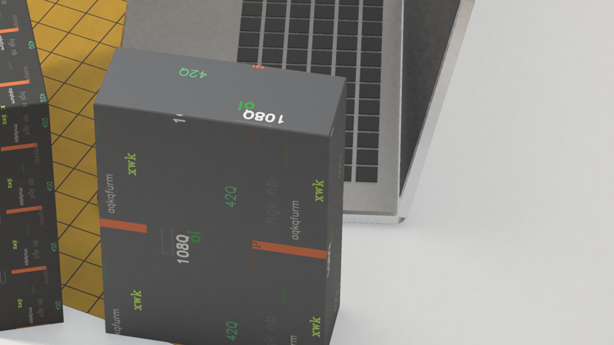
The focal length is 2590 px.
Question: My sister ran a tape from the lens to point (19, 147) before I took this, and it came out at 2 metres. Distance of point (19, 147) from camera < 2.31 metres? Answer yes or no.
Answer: yes

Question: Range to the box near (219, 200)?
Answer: about 2 metres

